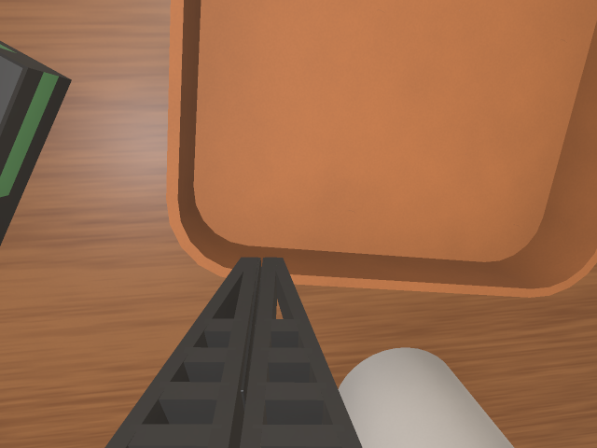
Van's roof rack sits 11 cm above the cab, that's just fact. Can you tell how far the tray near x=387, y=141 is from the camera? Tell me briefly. 15 cm.
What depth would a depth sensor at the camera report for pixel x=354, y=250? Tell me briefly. Looks like 16 cm.
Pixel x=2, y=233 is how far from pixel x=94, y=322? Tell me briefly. Looks like 5 cm.
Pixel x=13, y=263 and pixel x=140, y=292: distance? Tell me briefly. About 5 cm, straight-line.
